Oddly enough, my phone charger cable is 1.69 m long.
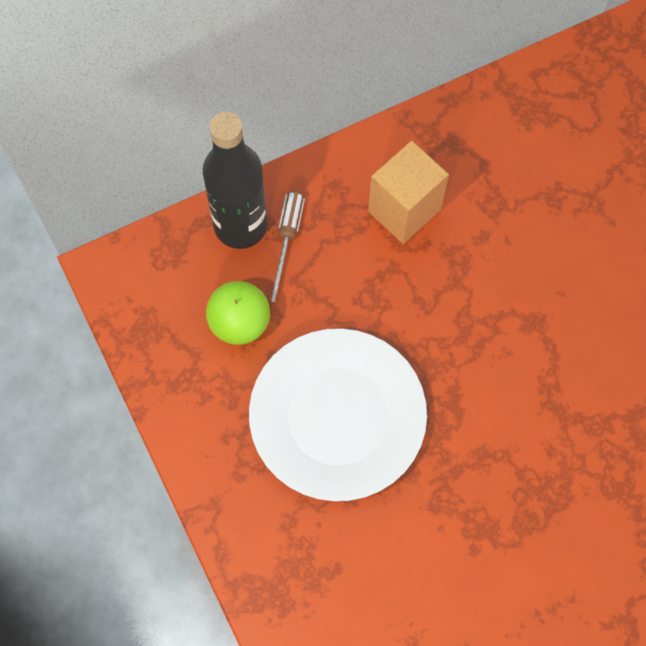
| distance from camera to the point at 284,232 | 1.38 m |
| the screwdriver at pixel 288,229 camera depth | 1.38 m |
